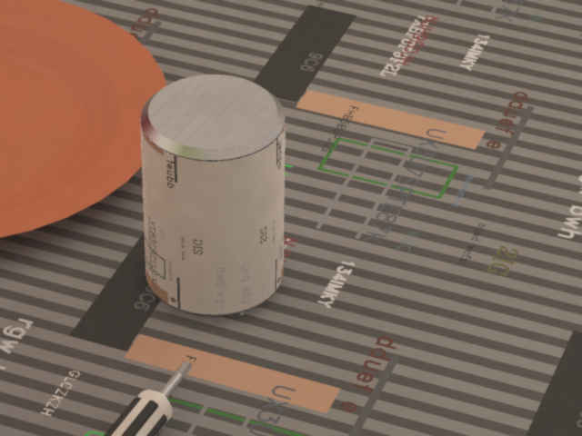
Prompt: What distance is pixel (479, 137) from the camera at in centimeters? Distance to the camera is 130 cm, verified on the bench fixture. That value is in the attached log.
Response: 130 cm

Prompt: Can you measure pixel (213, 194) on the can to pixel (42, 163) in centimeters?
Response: 18.3 cm

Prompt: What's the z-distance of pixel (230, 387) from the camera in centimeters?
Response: 112.9 cm

